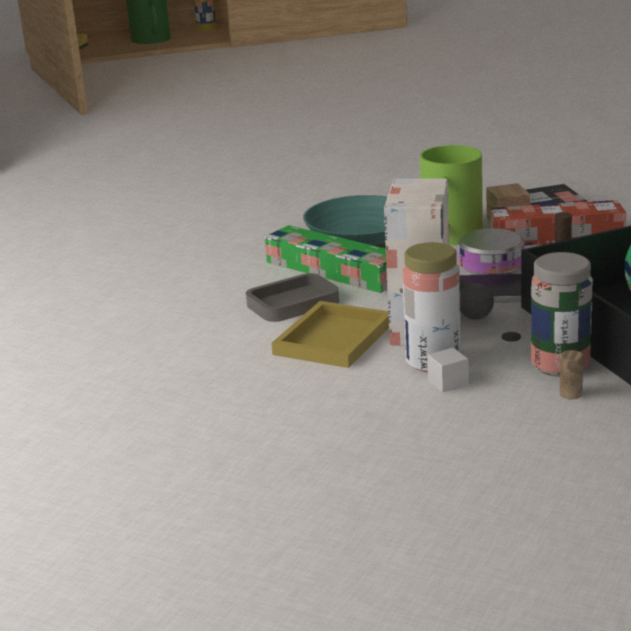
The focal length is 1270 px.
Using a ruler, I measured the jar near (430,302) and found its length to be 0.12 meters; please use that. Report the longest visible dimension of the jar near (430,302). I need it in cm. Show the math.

True size = 12.0 cm (your figure)
There's nothing to calculate: the length is 12.0 cm.
